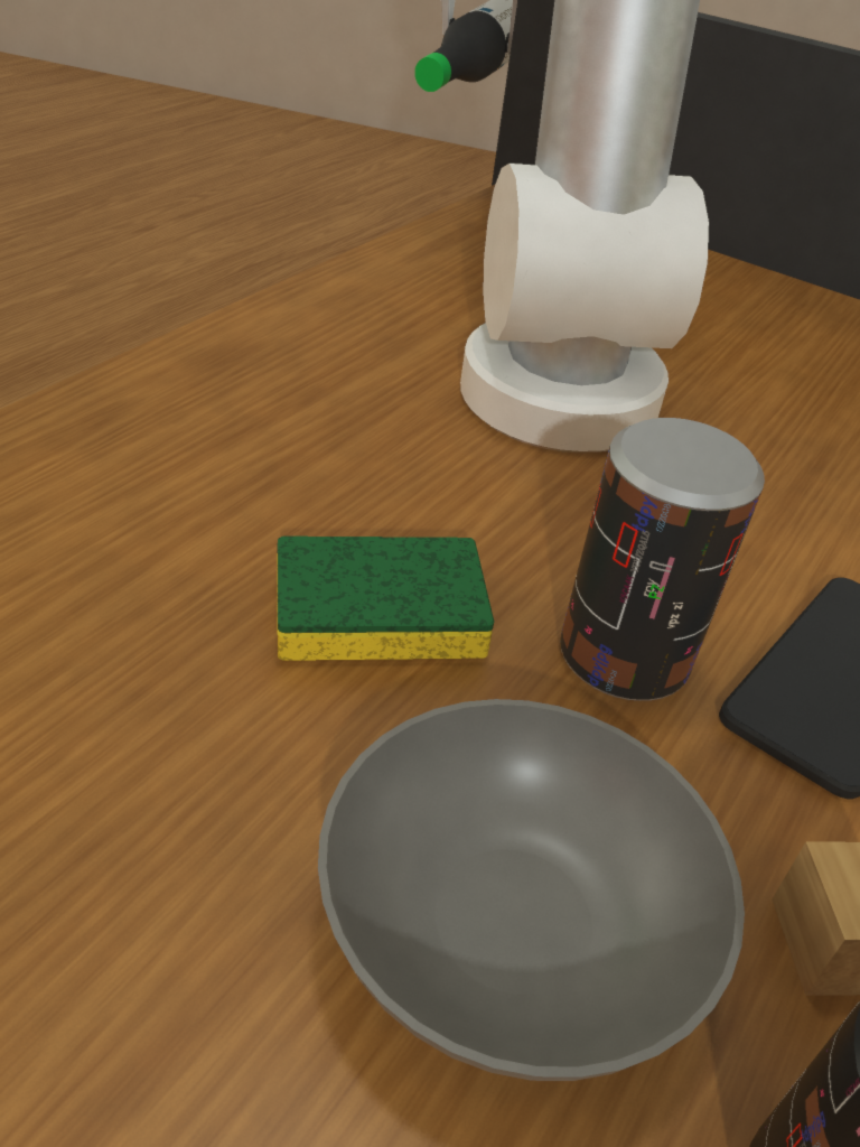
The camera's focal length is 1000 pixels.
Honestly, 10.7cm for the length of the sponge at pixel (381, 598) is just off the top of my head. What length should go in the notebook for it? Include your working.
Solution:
Depth ≈ 47.9 cm
Edges: (278, 598), (488, 598)
Size in the image = 488 - 278 = 210 px
Physical size = depth * size in the image / focal length = 47.9 * 210 / 1000 = 10.1 cm
